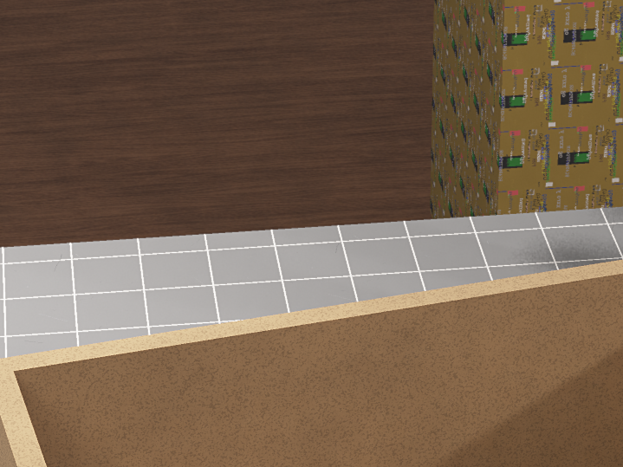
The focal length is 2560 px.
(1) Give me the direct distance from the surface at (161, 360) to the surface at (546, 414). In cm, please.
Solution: 20.2 cm
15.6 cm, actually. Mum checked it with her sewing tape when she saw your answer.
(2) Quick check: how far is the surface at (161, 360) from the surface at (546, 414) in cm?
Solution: 15.6 cm
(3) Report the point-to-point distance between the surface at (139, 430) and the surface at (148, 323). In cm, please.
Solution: 24.9 cm
